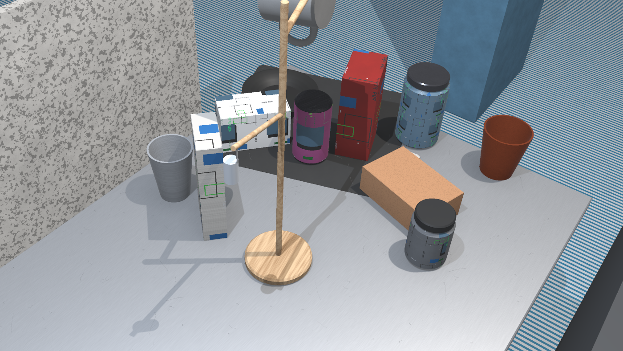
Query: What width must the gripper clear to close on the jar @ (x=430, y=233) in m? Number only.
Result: 0.064
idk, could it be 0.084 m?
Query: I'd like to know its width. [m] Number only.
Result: 0.064
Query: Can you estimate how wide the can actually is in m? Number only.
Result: 0.064
